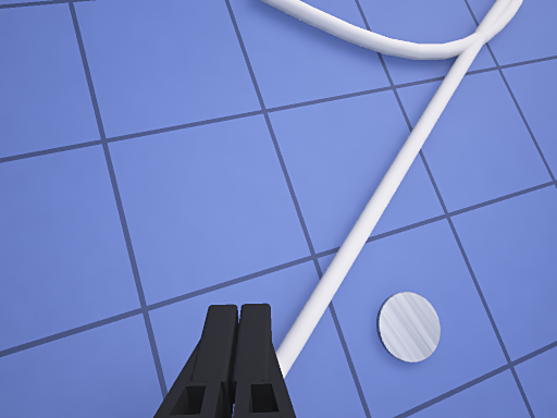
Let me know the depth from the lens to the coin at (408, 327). around 123 mm
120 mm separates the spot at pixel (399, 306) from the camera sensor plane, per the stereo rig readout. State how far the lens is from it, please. 120 mm
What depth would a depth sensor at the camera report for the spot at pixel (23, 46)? around 119 mm
